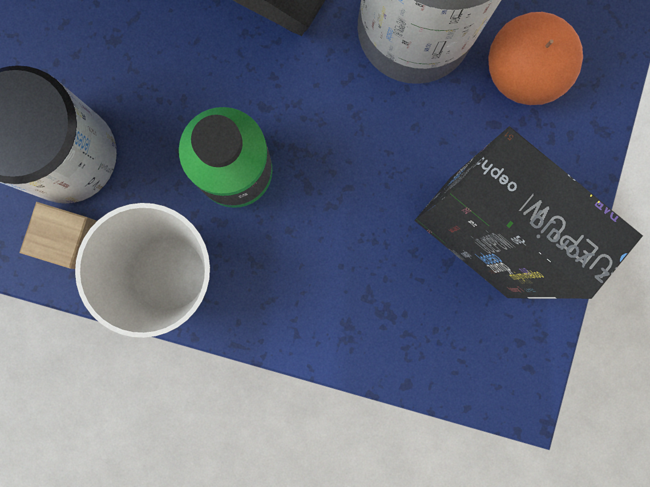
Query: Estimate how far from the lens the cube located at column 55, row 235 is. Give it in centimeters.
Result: About 55.5 cm
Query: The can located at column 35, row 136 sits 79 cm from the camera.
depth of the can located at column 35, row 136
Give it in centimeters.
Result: 79 cm
